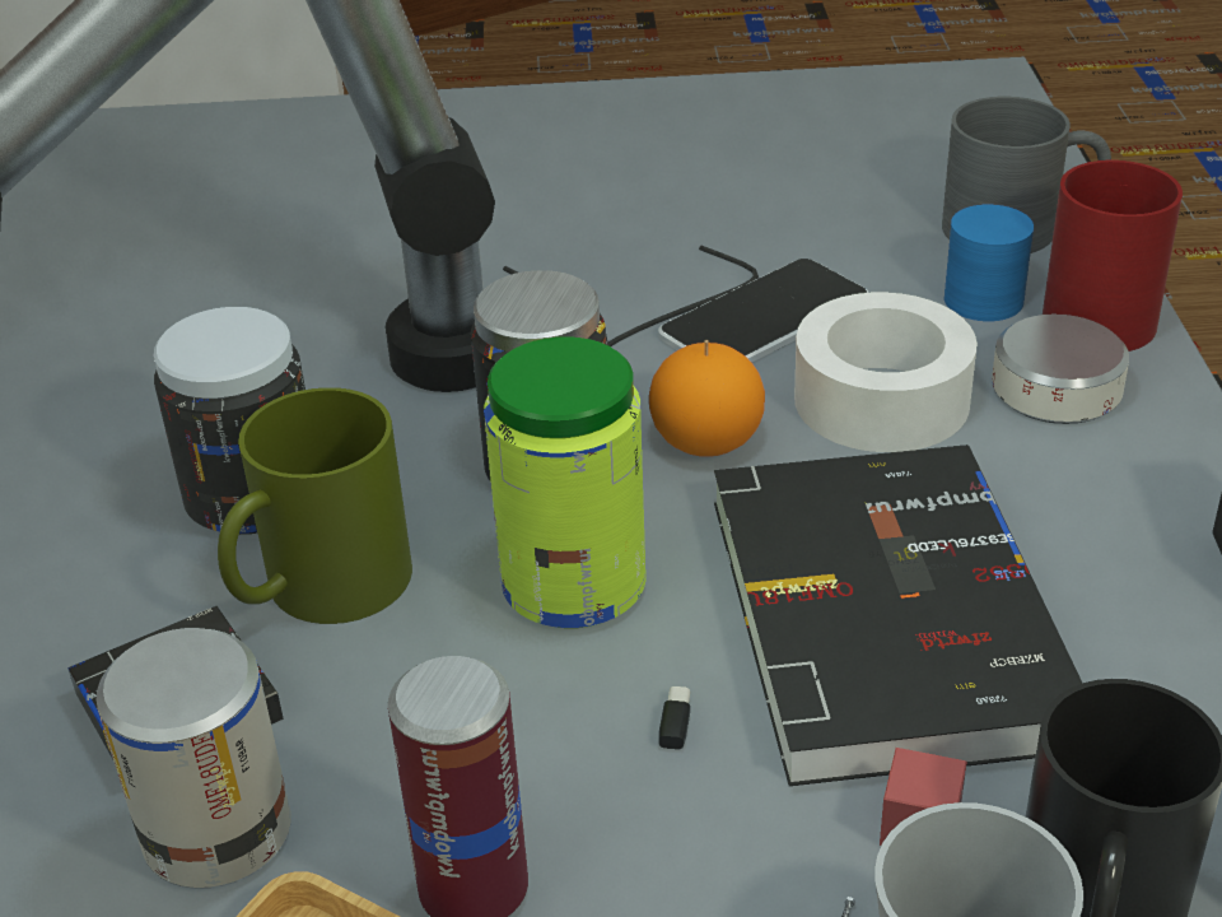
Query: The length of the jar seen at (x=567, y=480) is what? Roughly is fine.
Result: Roughly 16 cm at its longest.
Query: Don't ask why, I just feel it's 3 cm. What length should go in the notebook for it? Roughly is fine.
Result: Roughly 16 cm.
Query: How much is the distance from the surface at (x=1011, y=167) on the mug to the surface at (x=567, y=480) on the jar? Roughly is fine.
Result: 51 cm
